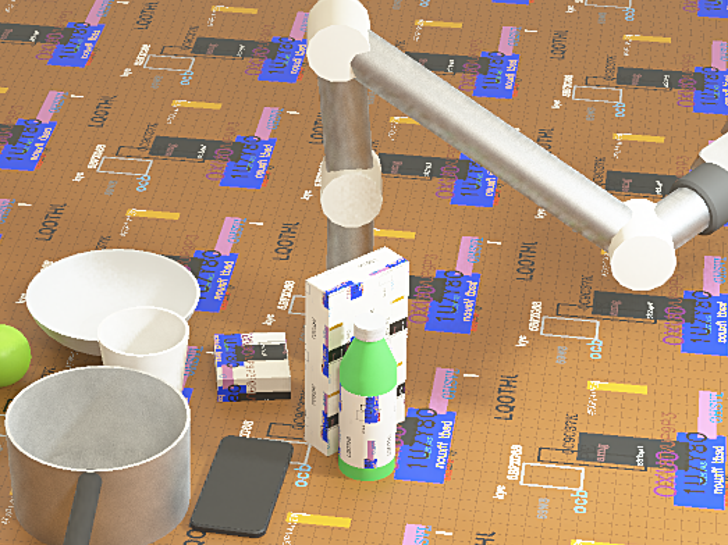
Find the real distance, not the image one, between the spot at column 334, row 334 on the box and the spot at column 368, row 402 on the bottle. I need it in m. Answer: About 0.07 m.
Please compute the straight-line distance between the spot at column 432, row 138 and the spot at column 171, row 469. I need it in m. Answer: Close to 0.81 m.
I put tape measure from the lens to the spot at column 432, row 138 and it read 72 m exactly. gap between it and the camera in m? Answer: It looks closer to 2.97 m, so I'd double-check that 72 m.
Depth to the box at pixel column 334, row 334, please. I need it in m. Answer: It's roughly 2.35 m from the lens.
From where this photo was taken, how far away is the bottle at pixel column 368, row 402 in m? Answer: 2.34 m from the camera.
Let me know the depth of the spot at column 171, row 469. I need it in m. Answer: Somewhere near 2.28 m.
